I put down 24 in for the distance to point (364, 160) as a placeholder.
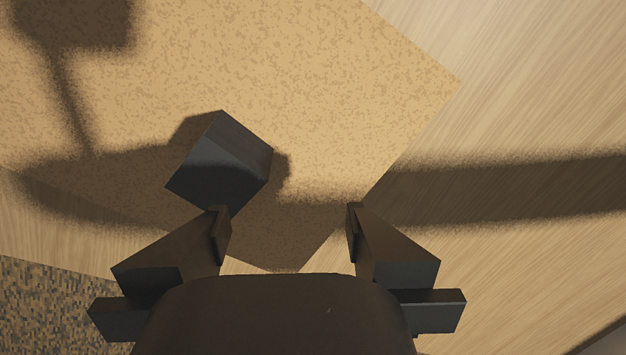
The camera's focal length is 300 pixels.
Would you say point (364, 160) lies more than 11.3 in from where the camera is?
Nope.
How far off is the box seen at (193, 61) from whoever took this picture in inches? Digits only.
6.5
